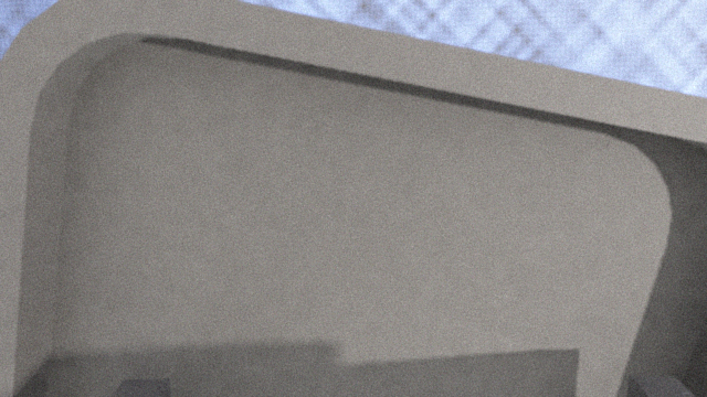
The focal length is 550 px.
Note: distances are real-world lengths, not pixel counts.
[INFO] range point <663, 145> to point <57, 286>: 4.5 inches.
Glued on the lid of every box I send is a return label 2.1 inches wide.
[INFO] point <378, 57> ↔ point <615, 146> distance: 1.9 inches.
